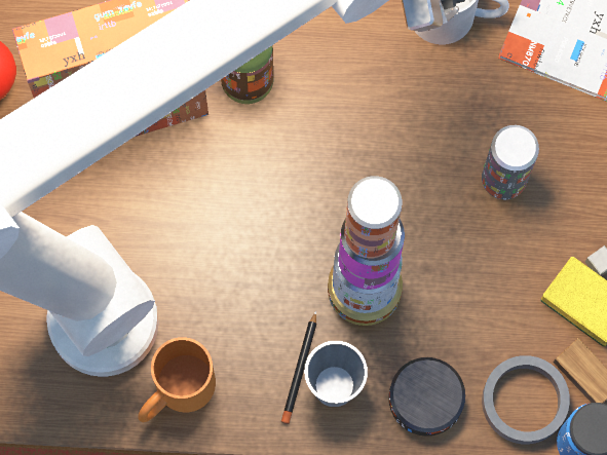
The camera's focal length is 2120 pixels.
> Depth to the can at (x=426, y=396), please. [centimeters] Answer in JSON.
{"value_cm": 237}
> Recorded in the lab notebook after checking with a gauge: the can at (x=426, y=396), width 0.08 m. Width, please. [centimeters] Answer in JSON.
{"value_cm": 8}
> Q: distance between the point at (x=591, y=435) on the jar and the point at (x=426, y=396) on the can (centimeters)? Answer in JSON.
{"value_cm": 18}
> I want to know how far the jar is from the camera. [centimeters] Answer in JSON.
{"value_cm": 215}
